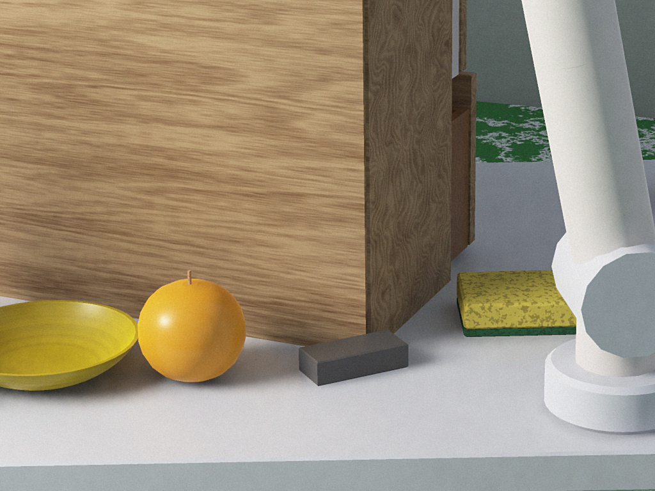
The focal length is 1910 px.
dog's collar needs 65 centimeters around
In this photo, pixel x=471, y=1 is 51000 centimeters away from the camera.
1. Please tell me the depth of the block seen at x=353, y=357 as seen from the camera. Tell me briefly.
Somewhere near 138 centimeters.
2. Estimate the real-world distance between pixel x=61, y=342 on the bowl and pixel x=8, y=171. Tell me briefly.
approx 15 centimeters
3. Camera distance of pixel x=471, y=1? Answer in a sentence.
About 453 centimeters, going by the photo. Is 51000 centimeters a typo?
